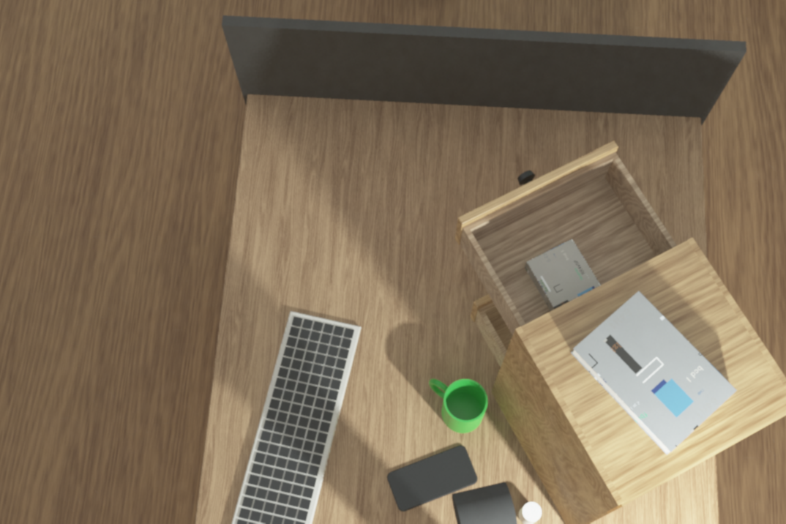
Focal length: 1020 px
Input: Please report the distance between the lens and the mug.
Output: 1.78 m
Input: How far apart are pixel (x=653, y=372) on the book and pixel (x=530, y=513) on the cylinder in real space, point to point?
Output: 0.42 m
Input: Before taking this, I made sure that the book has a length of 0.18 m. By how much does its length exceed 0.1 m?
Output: 0.08 m
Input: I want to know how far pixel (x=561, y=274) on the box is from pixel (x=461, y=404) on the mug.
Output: 0.37 m
